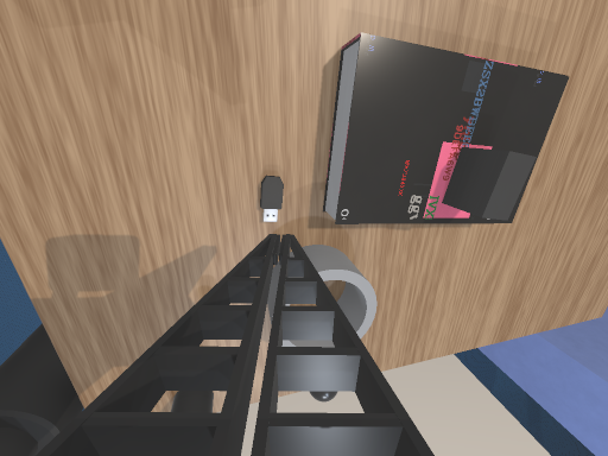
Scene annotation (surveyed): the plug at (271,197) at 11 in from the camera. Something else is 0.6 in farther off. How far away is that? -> It works out to 11.6 in.
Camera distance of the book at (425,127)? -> 10.2 in from the camera.
